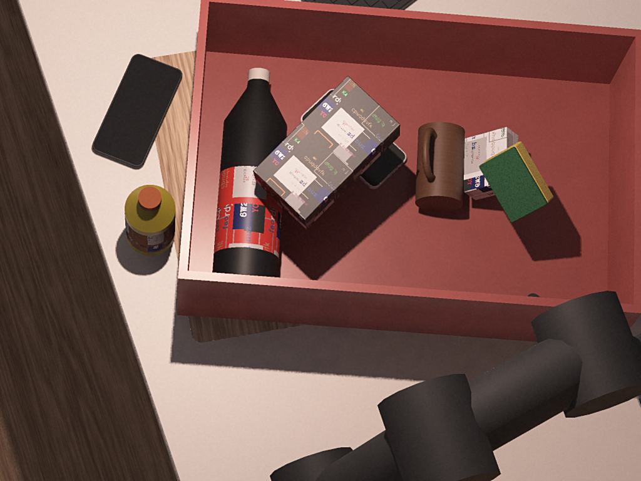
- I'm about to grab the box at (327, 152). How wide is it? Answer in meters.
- 0.1 m
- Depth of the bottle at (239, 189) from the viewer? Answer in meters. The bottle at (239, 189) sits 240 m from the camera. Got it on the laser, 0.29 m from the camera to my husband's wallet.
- 240 m can't be right. It looks like about 2.7 m.
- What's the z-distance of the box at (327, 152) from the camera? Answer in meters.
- 2.64 m
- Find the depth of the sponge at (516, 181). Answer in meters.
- 2.68 m
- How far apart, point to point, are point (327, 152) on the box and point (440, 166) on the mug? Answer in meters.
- 0.19 m
